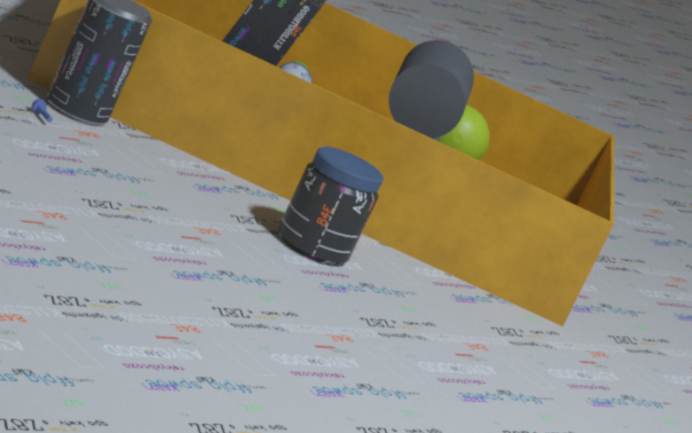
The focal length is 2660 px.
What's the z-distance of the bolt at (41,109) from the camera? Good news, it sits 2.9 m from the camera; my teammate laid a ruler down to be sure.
2.9 m
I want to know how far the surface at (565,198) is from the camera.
~3.44 m
